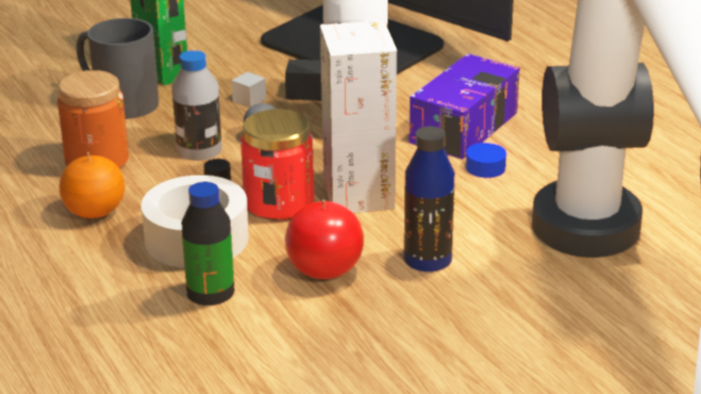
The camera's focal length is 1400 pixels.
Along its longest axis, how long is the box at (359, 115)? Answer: 21 centimetres
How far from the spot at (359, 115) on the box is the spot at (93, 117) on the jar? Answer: 32 centimetres
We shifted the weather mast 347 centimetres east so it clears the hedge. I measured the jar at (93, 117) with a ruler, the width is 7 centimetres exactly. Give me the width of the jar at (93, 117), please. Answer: 7 centimetres
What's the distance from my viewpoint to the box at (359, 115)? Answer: 145 centimetres
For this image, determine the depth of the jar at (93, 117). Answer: 153 centimetres
